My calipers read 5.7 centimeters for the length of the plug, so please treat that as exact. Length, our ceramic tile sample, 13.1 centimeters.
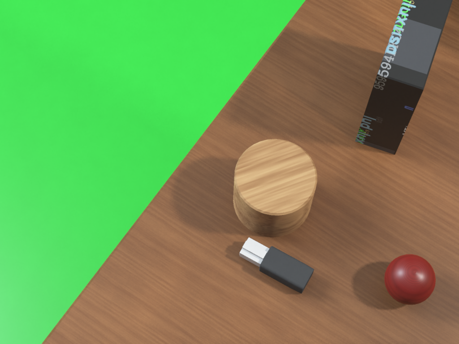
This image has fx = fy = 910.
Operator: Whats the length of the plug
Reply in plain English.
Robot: 5.7 centimeters end to end.
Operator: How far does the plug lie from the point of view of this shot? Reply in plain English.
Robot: Depth: 69.8 centimeters.
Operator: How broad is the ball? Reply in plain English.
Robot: 3.7 centimeters wide.
